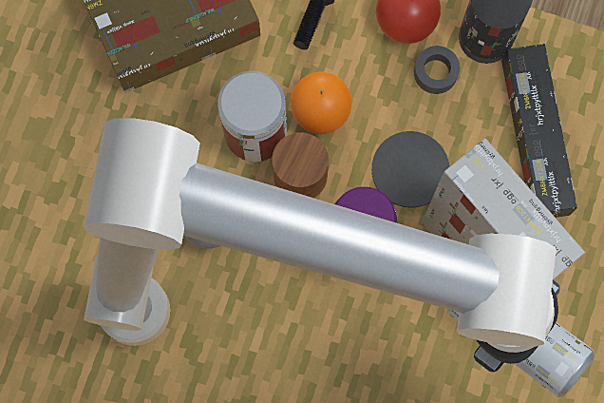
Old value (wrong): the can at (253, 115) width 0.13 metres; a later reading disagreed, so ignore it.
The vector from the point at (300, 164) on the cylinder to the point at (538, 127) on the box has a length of 0.28 metres.
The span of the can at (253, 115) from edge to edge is 0.07 metres.
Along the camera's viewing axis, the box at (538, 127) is 1.31 metres out.
